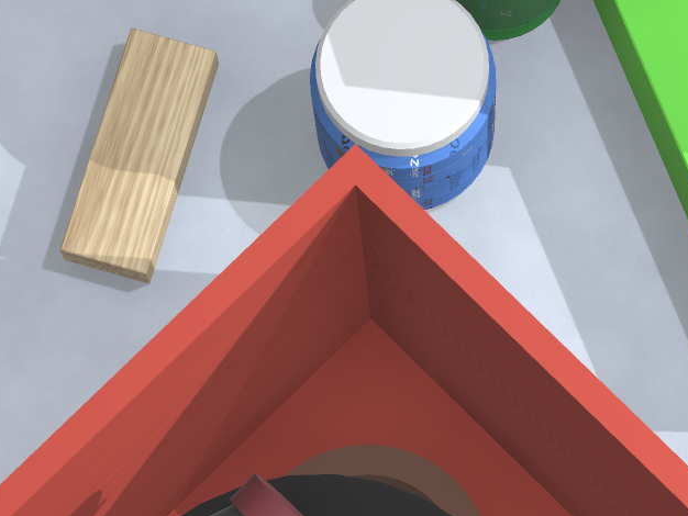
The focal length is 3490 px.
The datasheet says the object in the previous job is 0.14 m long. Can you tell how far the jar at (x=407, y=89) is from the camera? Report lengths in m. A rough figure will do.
Depth: 1.4 m.

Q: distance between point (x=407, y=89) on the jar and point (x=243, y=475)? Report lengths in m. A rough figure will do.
roughly 0.2 m

